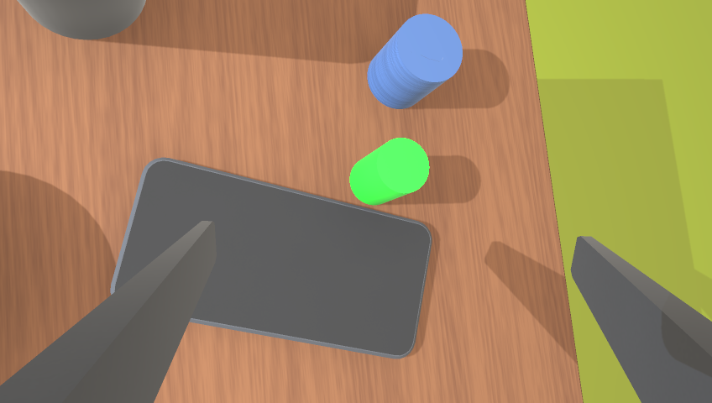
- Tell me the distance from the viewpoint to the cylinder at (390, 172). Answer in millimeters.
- 262mm.
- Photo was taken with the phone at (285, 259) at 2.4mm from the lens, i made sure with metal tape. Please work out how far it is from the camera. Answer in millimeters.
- It looks closer to 277mm, so I'd double-check that 2.4mm.
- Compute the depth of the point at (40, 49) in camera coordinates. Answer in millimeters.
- 264mm.
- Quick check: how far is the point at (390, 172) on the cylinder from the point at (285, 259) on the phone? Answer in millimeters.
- 67mm.
